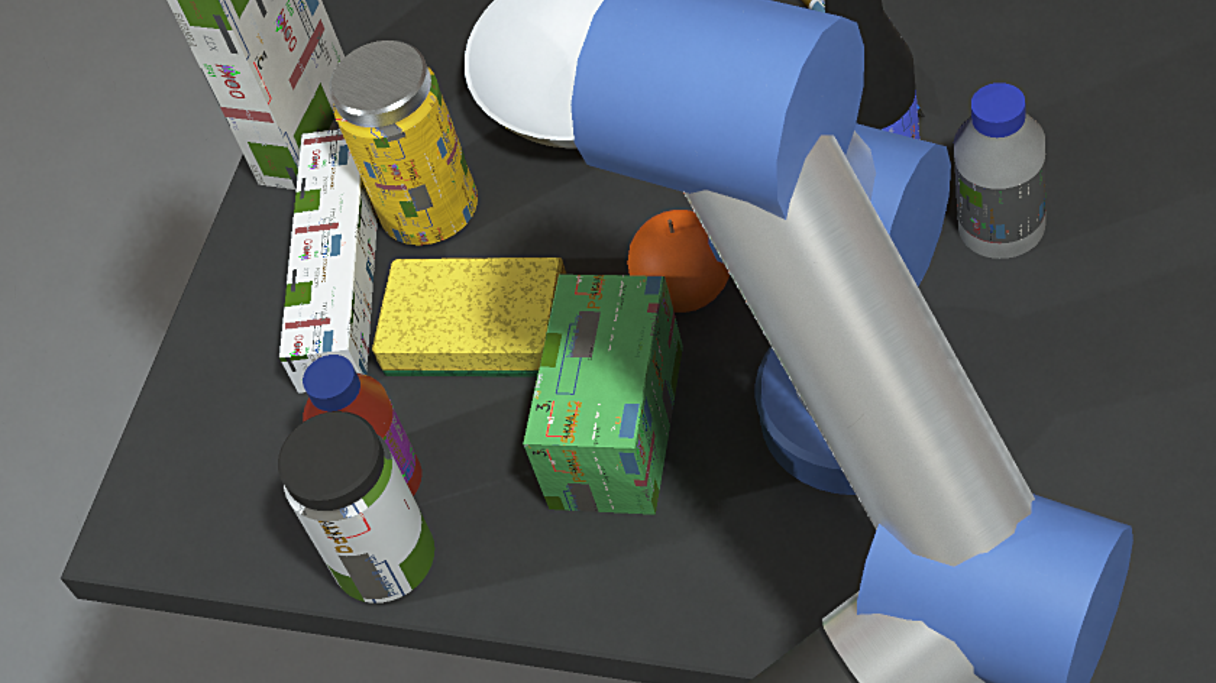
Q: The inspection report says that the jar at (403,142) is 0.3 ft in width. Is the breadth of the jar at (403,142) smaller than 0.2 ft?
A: No
